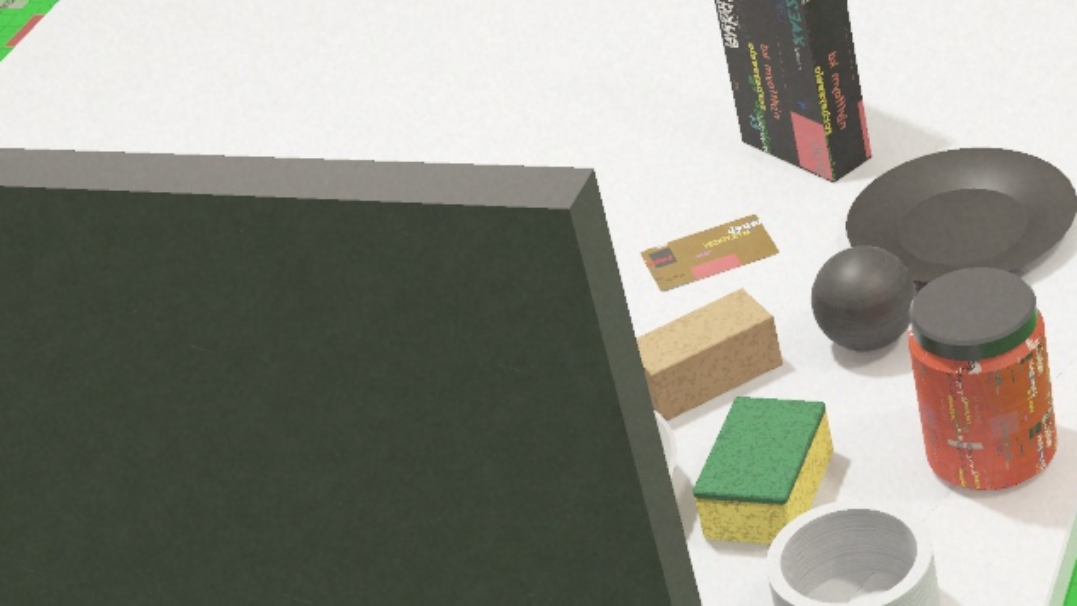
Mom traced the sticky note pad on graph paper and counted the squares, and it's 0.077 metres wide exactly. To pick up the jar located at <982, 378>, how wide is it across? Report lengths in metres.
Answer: 0.08
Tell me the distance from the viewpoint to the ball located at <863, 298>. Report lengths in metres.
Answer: 1.49
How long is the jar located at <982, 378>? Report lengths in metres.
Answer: 0.13
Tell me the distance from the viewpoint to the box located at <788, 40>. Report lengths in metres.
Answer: 1.64
